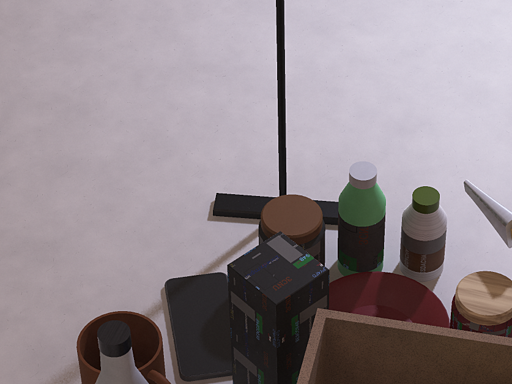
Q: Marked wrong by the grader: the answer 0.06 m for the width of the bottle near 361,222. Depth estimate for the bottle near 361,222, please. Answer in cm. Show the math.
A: Actual size ≈ 5.1 cm
Endpoints: (338, 218), (385, 219)
Size in the image = sqrt((385 - 338)^2 + (219 - 218)^2) = 47 px
Focal length ≈ 1720 px
Distance from the camera = focal length * actual size / size in the image = 1720 * 5.1 / 47 = 186.6 cm
